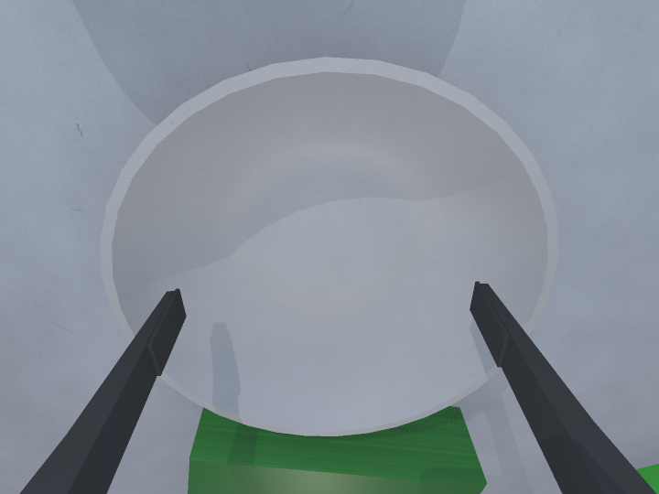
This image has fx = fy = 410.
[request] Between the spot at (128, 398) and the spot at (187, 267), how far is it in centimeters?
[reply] 5.3
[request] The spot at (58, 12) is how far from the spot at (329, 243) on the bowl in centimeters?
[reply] 10.2
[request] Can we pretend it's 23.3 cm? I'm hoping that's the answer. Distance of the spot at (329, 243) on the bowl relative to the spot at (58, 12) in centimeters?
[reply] 10.2
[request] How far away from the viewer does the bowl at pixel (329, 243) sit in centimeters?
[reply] 14.5
